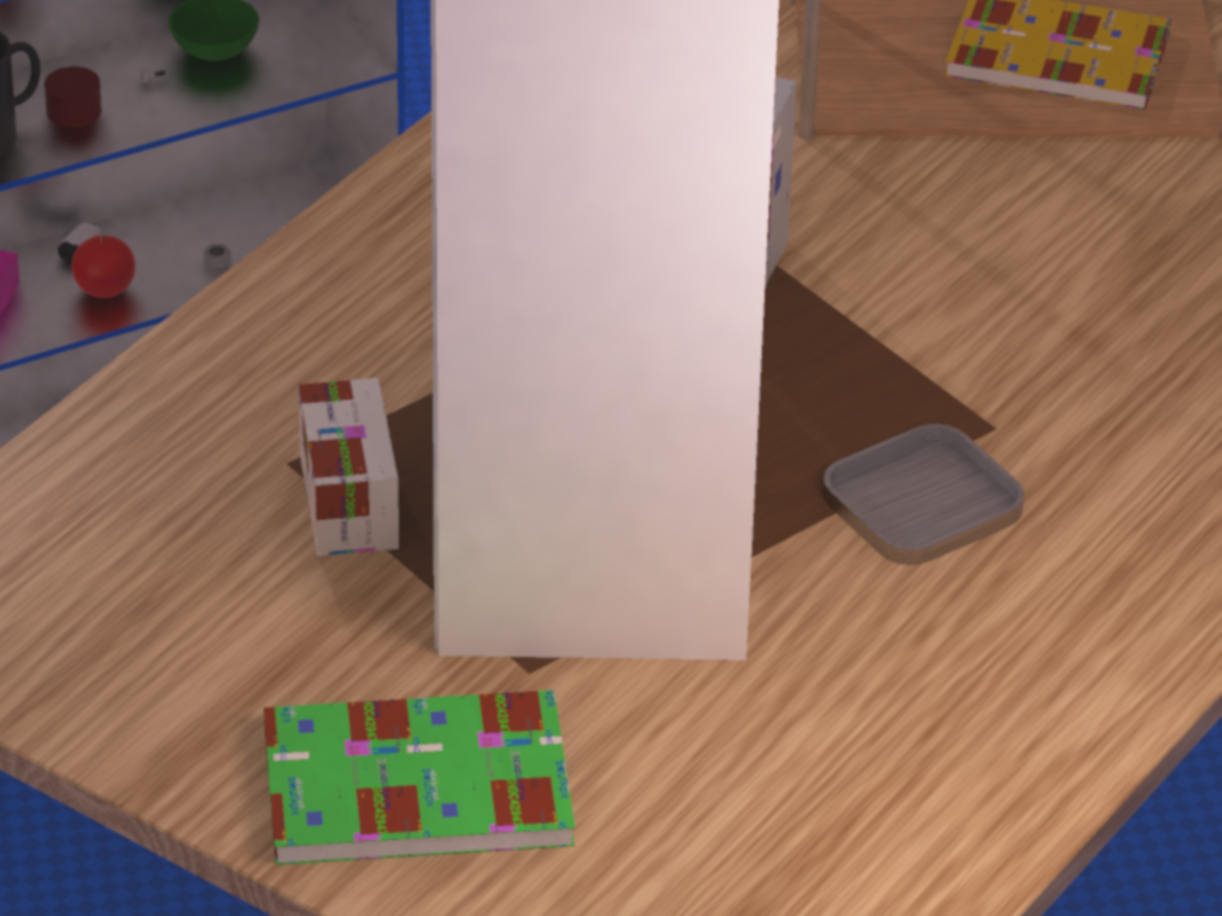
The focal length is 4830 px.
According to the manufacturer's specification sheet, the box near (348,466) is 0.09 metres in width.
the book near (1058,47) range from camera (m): 5.46
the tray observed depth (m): 4.89
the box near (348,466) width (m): 0.09
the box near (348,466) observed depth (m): 4.77
